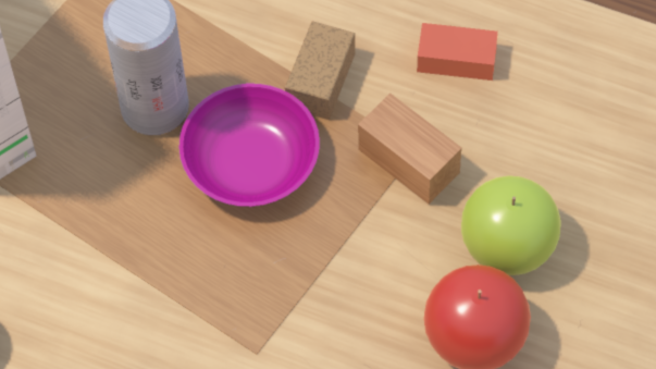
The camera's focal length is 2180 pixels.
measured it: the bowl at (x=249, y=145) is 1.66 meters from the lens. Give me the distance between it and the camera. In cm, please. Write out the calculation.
Depth ≈ 166.0 cm, as given
No estimate is needed, so the answer is 166.0 cm.
